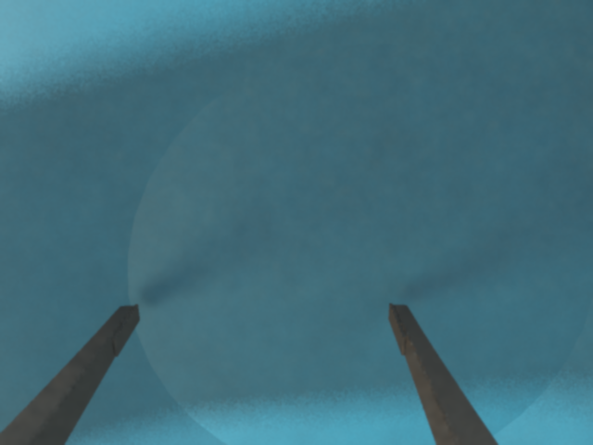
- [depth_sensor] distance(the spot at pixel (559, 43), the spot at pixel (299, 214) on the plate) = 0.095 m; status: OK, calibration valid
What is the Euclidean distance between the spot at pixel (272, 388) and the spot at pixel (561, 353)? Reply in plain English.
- Taking depth into account, the spot at pixel (272, 388) and the spot at pixel (561, 353) are 0.111 m apart.
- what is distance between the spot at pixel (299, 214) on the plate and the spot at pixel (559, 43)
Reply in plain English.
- In the real scene, the spot at pixel (299, 214) on the plate and the spot at pixel (559, 43) are separated by 0.095 m, point to point.
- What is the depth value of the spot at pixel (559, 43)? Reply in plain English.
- The spot at pixel (559, 43) has a depth from the camera of 0.14 m.
